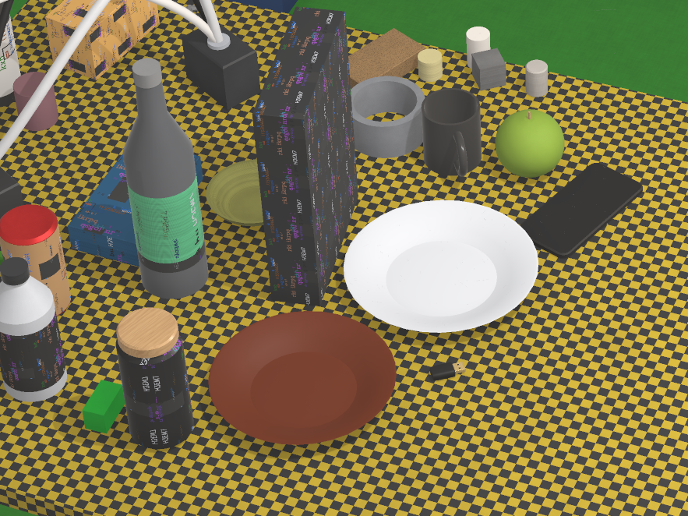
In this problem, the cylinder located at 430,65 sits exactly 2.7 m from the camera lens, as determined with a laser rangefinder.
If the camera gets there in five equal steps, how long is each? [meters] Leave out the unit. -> 0.54
